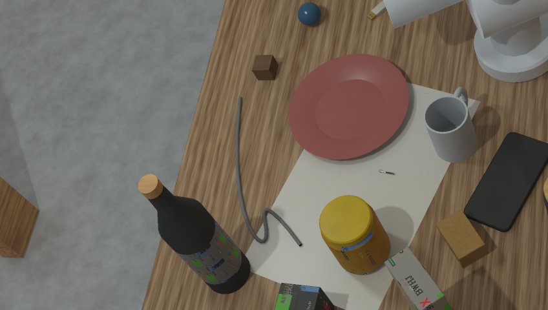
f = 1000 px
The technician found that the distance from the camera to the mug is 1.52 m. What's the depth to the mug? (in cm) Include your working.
Depth = 152.0 cm (from the question)
There's nothing to calculate: the depth is 152.0 cm.
